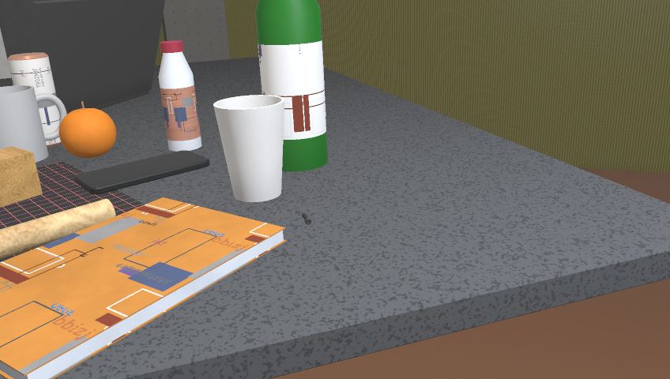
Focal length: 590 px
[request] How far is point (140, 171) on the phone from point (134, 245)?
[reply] The direct distance between point (140, 171) on the phone and point (134, 245) works out to 23.3 cm.
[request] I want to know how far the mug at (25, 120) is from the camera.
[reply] In camera coordinates, the mug at (25, 120) has a depth of 78.2 cm.
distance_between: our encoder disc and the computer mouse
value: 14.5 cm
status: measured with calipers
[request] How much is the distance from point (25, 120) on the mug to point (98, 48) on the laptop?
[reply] A straight line from point (25, 120) on the mug to point (98, 48) on the laptop would be 32.1 cm long.
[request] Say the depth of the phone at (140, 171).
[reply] The camera sees the phone at (140, 171) at a depth of 71.2 cm.
